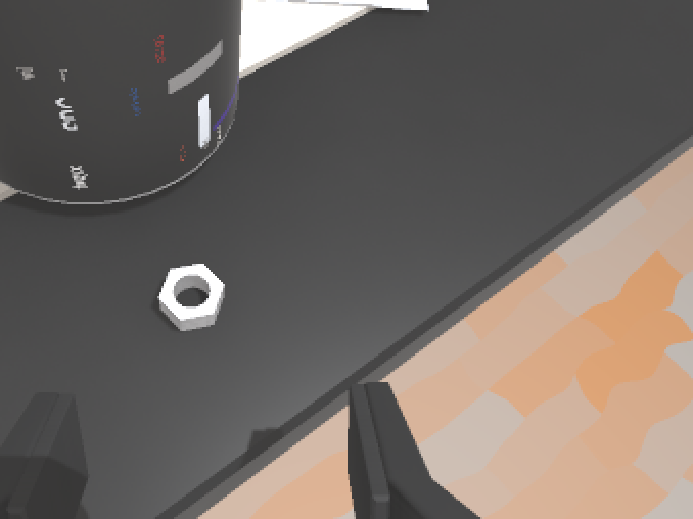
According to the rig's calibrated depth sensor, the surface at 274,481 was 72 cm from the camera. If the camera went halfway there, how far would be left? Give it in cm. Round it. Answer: 36 cm
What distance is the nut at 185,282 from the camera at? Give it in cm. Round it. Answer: 14 cm
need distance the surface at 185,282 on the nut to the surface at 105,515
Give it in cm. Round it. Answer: 5 cm
